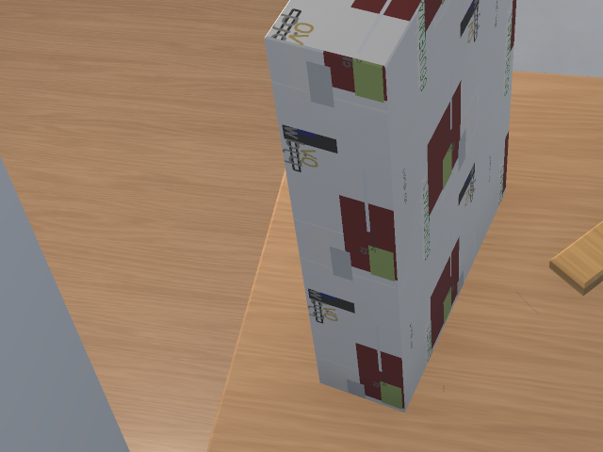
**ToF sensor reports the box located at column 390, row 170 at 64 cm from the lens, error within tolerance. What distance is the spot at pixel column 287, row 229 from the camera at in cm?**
The camera is 95.2 cm from the spot at pixel column 287, row 229.

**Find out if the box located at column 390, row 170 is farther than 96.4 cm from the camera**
No

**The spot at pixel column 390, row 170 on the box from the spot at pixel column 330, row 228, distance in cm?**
Straight line: 7.9 cm.

